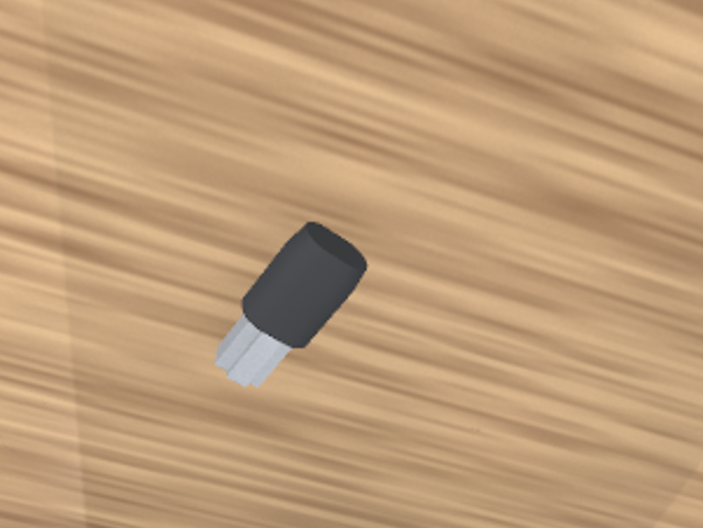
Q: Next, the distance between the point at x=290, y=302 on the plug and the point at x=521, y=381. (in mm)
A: Close to 64 millimetres.
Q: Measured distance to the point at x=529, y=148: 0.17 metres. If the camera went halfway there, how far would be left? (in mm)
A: Going by the figure you gave, it's 85 millimetres.
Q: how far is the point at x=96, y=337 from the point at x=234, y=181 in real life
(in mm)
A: I get 51 millimetres.
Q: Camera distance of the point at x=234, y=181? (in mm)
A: 170 millimetres.
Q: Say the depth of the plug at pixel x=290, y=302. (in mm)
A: That's 171 millimetres.
